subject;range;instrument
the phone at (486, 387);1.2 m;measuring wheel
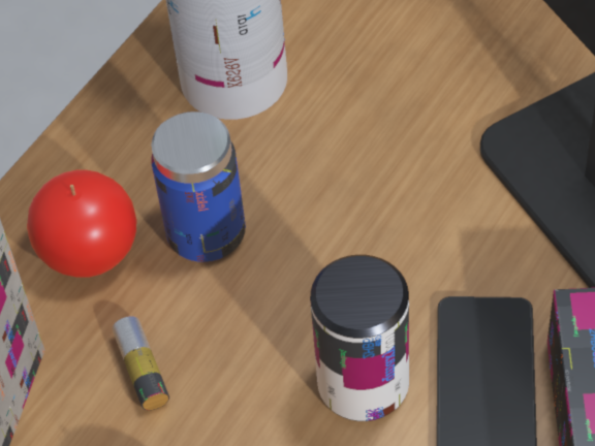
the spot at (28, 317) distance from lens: 1.2 m
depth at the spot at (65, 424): 1.2 m
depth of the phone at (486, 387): 1.2 m
